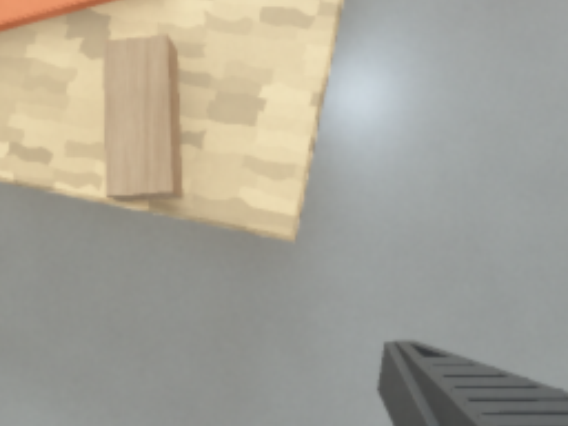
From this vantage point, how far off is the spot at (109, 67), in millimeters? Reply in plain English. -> Around 331 mm.
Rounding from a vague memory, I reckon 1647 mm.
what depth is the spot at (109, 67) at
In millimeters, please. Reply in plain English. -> It's roughly 331 mm from the lens.
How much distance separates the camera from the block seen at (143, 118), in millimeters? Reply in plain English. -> Maybe 327 mm.
